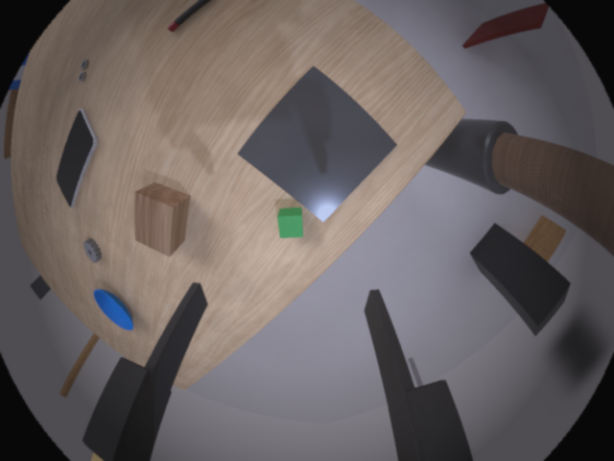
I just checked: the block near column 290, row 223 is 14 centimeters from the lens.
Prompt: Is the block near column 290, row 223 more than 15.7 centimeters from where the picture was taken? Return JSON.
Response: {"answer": false}

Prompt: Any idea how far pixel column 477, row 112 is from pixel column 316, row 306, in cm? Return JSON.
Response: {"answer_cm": 146.8}

